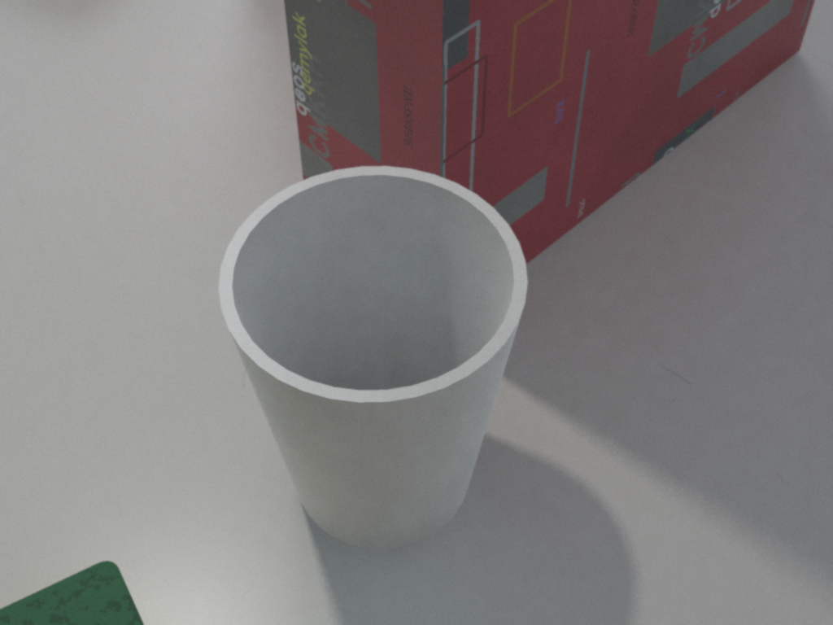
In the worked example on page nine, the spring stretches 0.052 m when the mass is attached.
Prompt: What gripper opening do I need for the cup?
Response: 0.07 m

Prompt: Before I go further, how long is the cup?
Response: 0.09 m

